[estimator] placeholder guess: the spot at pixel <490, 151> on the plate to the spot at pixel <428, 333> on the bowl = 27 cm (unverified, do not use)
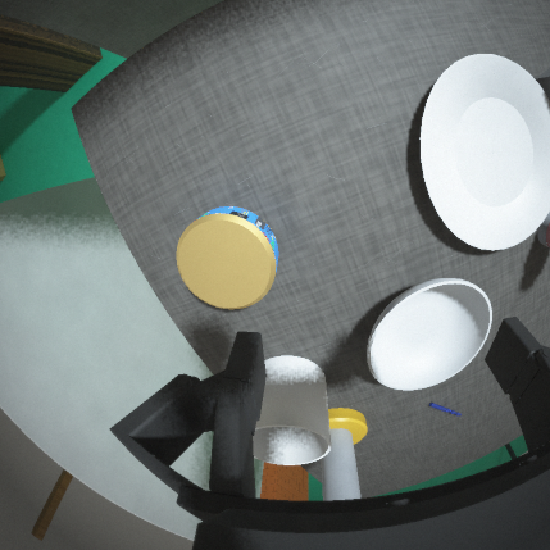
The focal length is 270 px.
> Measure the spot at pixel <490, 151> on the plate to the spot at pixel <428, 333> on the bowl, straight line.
The Euclidean distance from the spot at pixel <490, 151> on the plate to the spot at pixel <428, 333> on the bowl measures 20.1 cm.
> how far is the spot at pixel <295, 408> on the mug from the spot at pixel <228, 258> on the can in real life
Straight-line distance, the spot at pixel <228, 258> on the can to the spot at pixel <295, 408> on the mug: 14.6 cm.
